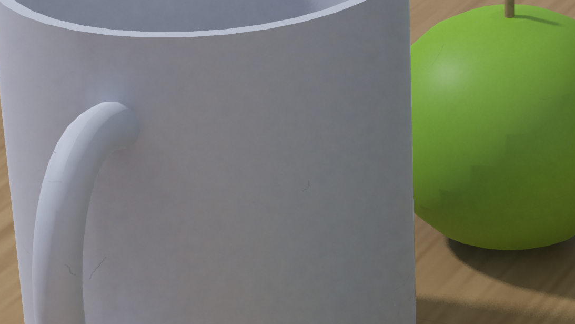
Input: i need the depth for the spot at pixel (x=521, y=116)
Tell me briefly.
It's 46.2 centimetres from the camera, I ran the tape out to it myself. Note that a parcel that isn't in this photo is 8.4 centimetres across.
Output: That's 46.2 centimetres.
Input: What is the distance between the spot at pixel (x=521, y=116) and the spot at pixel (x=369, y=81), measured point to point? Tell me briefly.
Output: Straight line: 7.7 centimetres.
